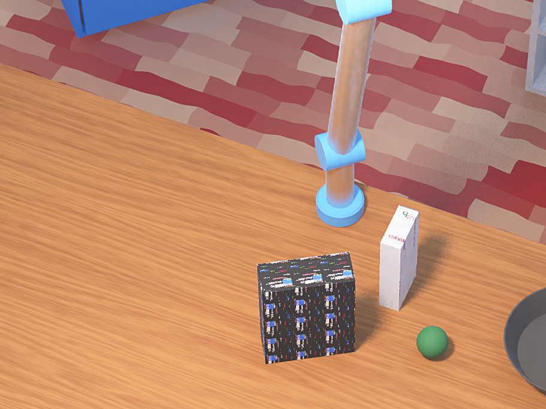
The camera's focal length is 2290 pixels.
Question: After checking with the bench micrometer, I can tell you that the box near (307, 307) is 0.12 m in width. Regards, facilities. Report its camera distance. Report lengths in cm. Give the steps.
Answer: Real size ≈ 12.0 cm (as stated)
Edge pixels: (259, 314), (355, 301)
Size in pixels = √((355 - 259)² + (314 - 301)²) = 97 px
Distance = focal length · real size / size in pixels = 2290 · 12.0 / 97 = 283.3 cm
